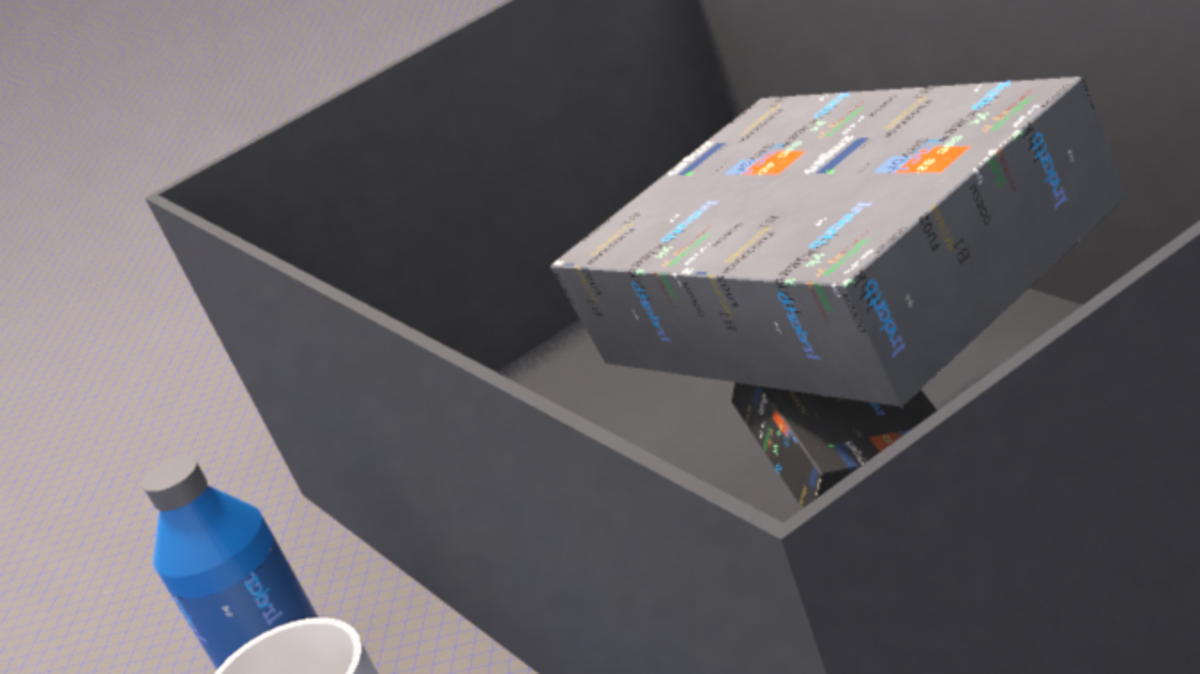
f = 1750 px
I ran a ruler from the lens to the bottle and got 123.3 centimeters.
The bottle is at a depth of 123.3 centimeters.
